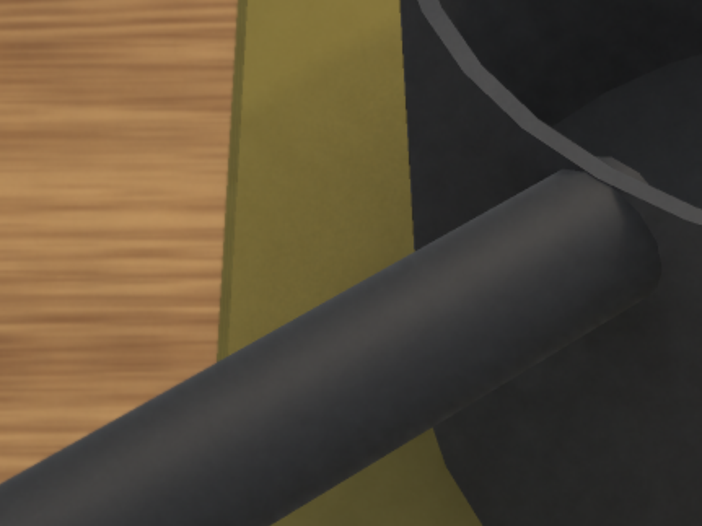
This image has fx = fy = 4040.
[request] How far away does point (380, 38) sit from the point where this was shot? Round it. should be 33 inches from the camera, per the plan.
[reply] Around 29 inches
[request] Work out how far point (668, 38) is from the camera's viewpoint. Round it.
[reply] Around 28 inches
